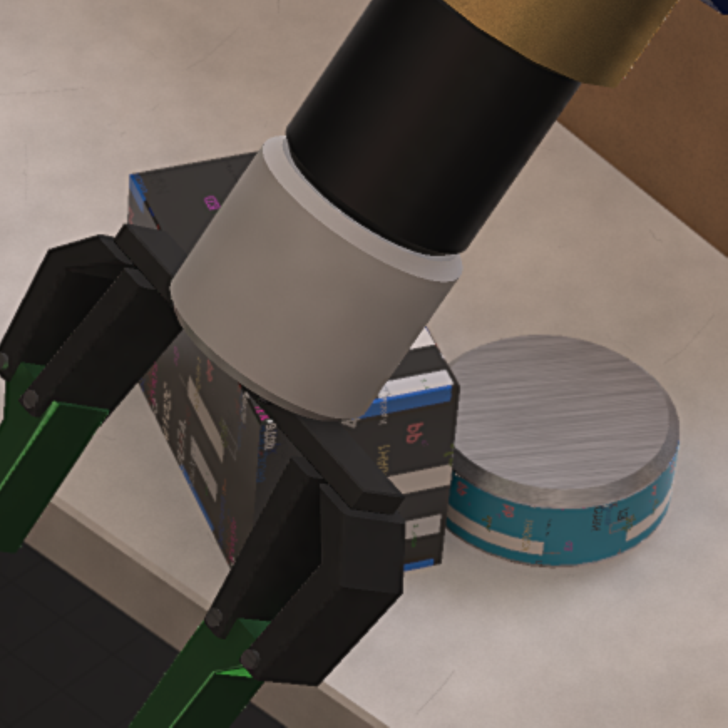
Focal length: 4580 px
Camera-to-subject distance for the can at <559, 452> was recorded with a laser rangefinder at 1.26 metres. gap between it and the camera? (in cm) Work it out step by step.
Distance: about 126.0 cm, as given
So the depth is 126.0 cm.
